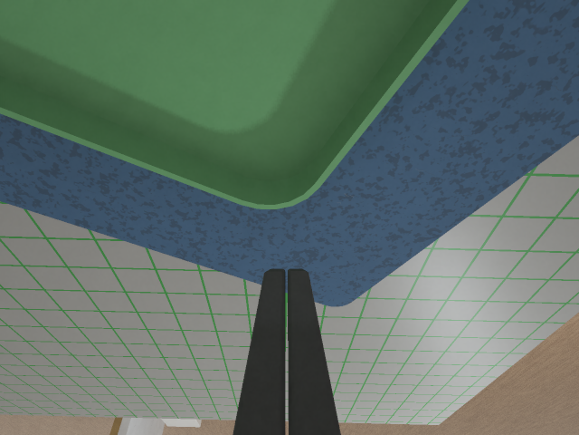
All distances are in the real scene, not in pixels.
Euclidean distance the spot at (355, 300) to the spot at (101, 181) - 0.222 meters
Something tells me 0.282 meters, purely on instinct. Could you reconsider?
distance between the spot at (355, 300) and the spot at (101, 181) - 0.222 meters
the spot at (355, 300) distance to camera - 0.311 meters
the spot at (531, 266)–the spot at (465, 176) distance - 0.124 meters
